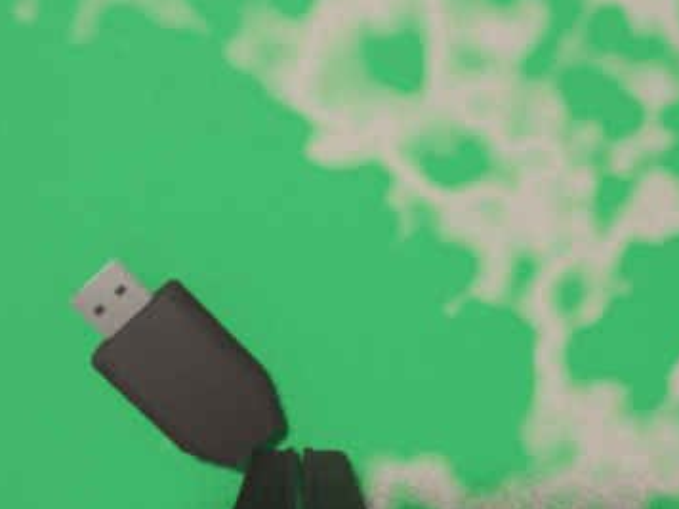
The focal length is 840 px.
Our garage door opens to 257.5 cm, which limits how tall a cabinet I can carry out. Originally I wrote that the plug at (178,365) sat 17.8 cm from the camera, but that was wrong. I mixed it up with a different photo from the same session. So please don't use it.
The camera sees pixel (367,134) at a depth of 11 cm.
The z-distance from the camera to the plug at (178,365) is 10.3 cm.
